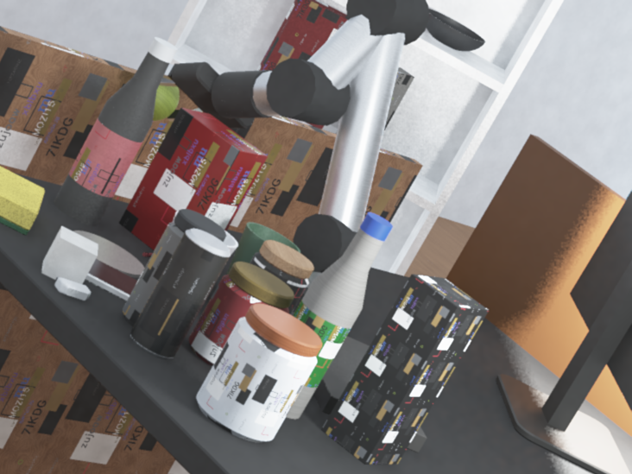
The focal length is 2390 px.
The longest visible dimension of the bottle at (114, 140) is 0.23 metres.
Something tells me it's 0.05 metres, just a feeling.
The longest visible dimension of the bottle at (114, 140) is 0.23 metres.
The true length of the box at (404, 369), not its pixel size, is 0.21 metres.
